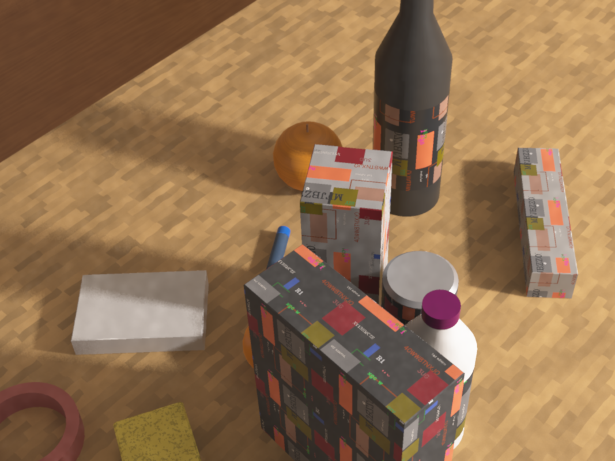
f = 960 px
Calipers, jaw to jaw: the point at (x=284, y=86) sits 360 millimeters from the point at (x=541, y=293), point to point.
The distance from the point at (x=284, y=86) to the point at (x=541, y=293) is 360 millimeters.
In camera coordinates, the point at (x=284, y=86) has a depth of 995 millimeters.
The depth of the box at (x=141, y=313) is 771 millimeters.
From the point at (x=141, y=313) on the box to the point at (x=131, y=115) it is 276 millimeters.
